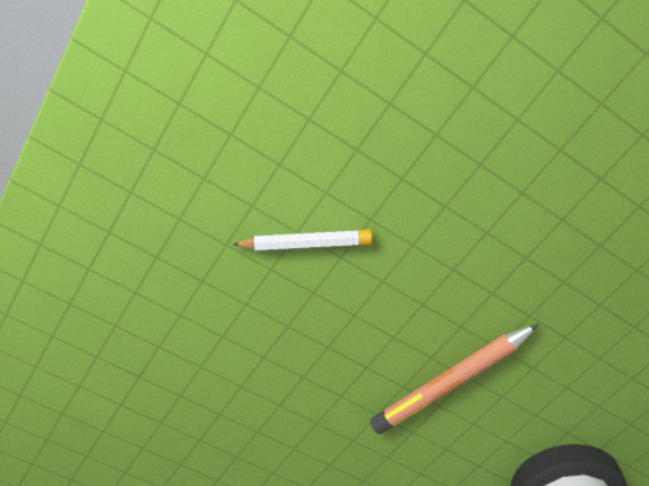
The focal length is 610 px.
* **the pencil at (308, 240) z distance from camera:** 391 mm
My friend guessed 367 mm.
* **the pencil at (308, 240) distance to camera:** 391 mm
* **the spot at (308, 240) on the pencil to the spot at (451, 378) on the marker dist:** 150 mm
